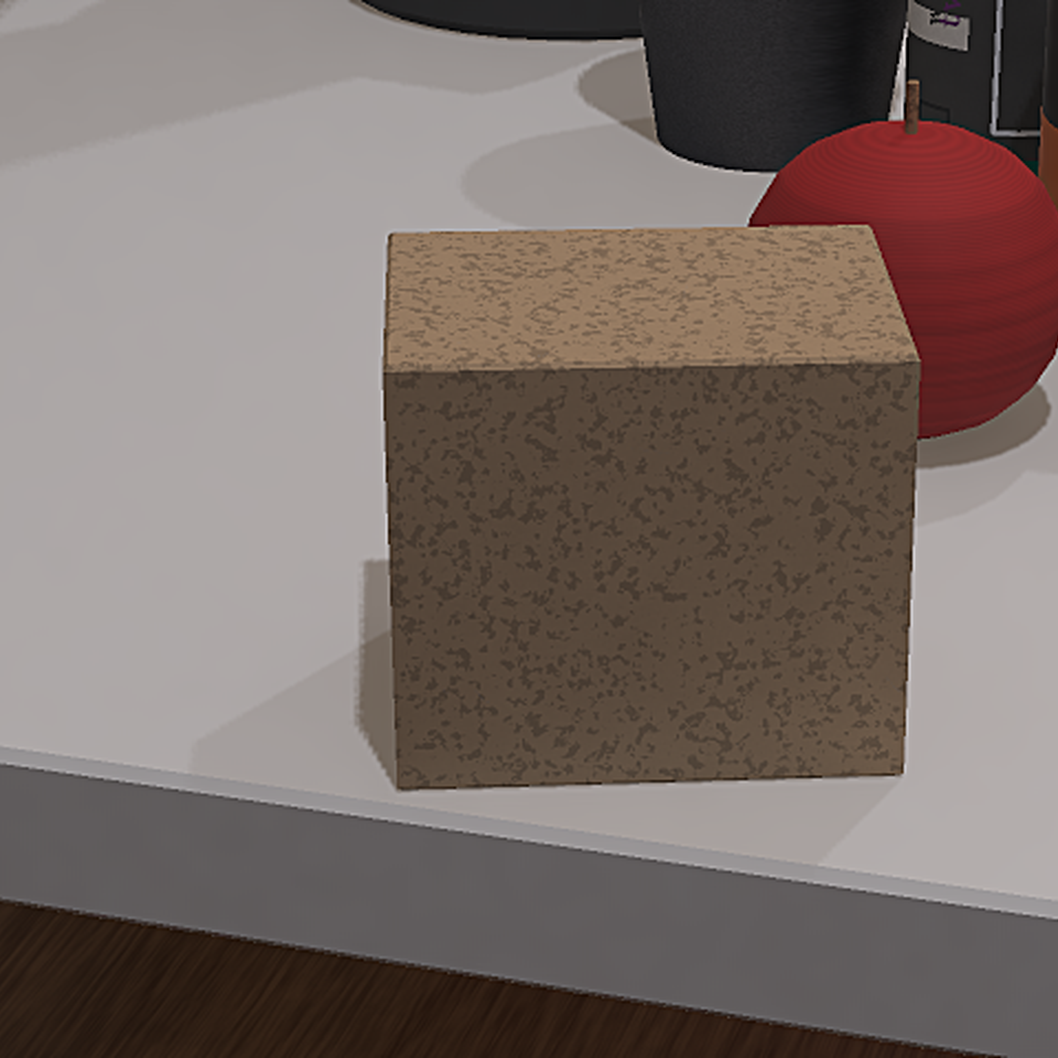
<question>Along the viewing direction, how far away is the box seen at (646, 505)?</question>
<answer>0.493 meters.</answer>
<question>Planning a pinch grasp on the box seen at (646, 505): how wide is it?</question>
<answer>0.081 meters.</answer>
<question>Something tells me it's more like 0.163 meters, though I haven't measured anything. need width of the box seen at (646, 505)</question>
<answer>0.081 meters.</answer>
